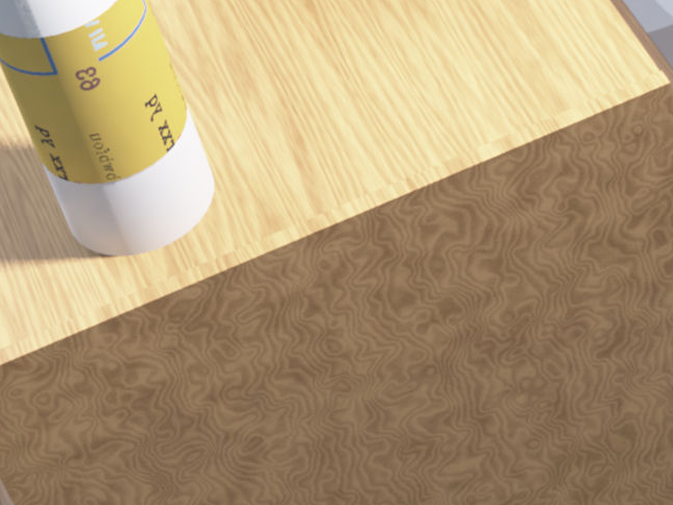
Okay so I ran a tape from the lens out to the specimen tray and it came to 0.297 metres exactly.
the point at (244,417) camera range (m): 1.105
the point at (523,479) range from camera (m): 1.186
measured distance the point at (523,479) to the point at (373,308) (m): 0.138
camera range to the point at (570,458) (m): 1.188
